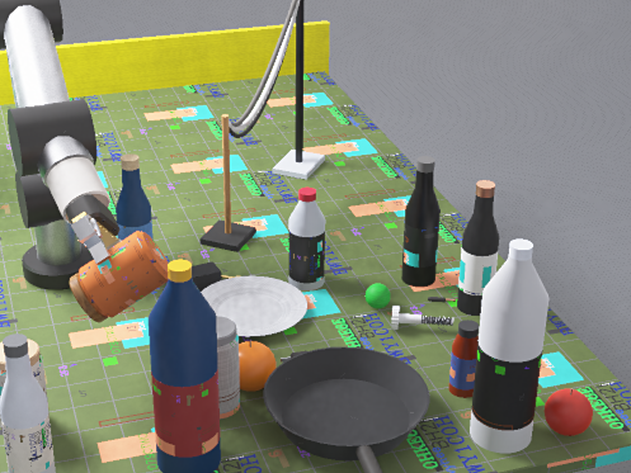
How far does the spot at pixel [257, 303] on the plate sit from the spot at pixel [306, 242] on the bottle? About 0.13 metres apart.
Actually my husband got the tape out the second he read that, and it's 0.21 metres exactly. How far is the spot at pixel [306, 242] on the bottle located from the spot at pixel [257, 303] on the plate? It comes to 0.21 metres.
